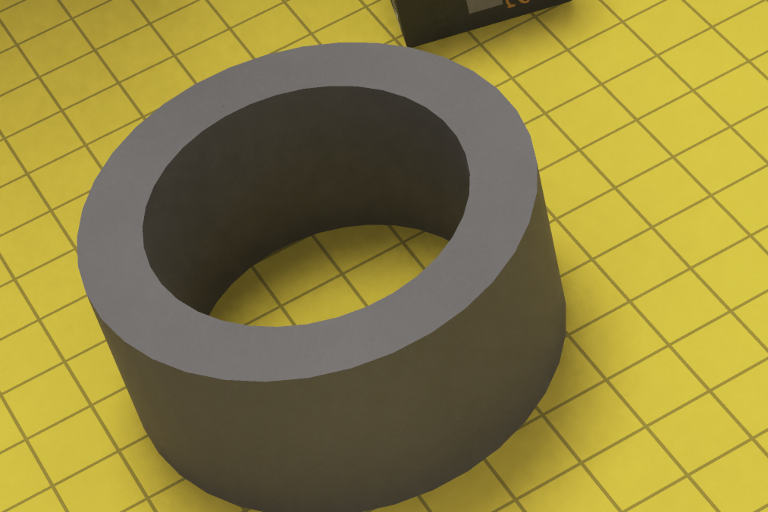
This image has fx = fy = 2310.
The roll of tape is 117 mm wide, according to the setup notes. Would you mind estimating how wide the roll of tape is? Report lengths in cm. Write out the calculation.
Physical span: about 11.7 cm (given)
Answer: 11.7 cm
